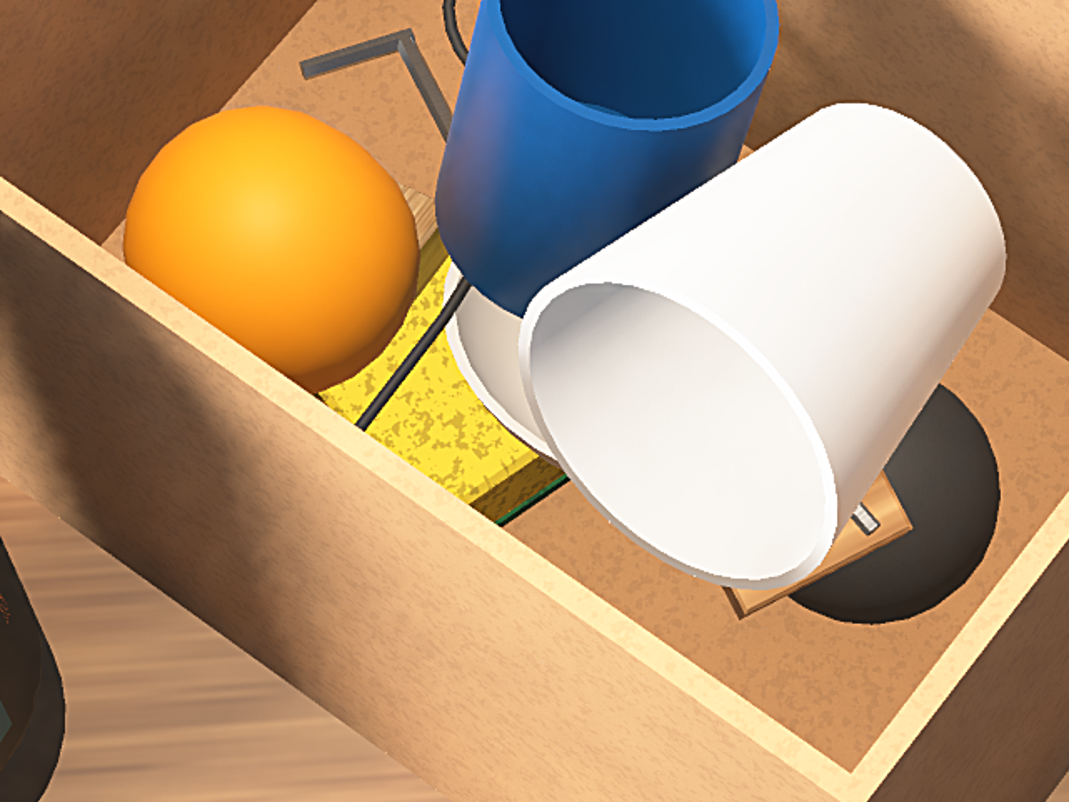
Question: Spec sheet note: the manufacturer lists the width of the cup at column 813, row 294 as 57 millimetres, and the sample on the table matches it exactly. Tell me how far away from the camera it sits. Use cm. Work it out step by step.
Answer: Actual span = 5.7 cm (as stated)
Edge pixels: (687, 195), (872, 483)
Span in pixels = sqrt((872 - 687)^2 + (483 - 195)^2) = 342 px
Focal length: about 4280 px
Distance = focal length * actual span / span in pixels = 4280 * 5.7 / 342 = 71.3 cm
